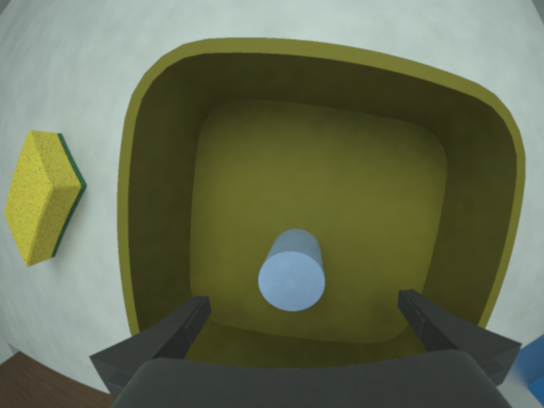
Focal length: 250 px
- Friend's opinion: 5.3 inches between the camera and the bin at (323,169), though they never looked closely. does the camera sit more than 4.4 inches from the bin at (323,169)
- Yes
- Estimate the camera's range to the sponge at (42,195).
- It's roughly 5.2 inches from the lens.
